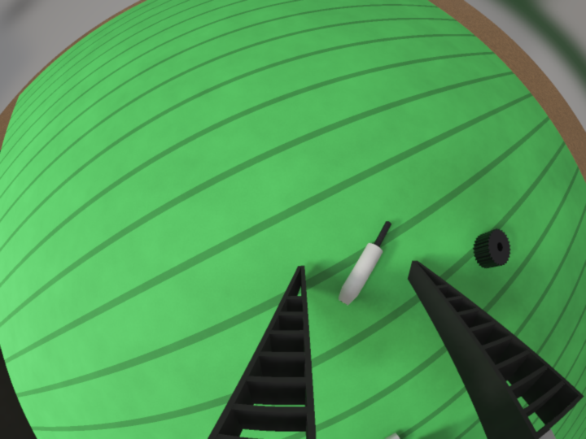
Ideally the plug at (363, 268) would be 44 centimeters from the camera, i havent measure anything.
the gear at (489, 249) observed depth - 11.8 centimeters
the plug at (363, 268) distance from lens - 12.3 centimeters
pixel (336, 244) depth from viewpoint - 13.7 centimeters
